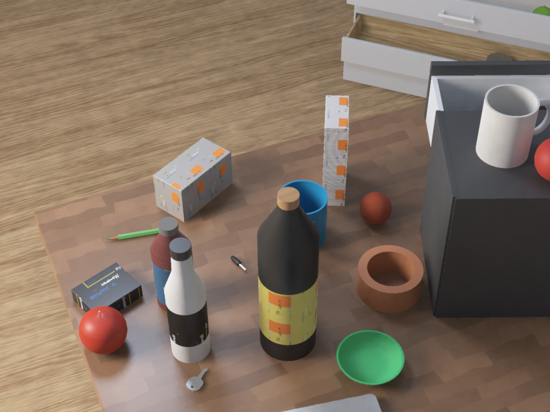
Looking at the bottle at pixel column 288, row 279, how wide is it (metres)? 0.09 m.
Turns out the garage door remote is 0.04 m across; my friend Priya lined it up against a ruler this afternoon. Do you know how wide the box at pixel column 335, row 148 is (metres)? 0.04 m.
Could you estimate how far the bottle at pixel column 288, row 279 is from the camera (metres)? 1.36 m.
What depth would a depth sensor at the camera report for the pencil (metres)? 1.68 m.
